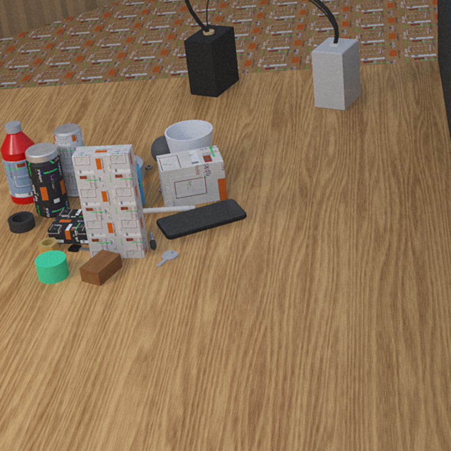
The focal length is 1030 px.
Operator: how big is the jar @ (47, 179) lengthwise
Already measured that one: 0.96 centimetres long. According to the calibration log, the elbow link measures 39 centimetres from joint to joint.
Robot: It looks closer to 14 centimetres, so I'd double-check that 0.96 centimetres.
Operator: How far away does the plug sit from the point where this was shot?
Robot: 174 centimetres
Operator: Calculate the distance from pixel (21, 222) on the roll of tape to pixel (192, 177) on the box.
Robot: 32 centimetres
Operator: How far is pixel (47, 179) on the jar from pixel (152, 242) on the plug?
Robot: 24 centimetres
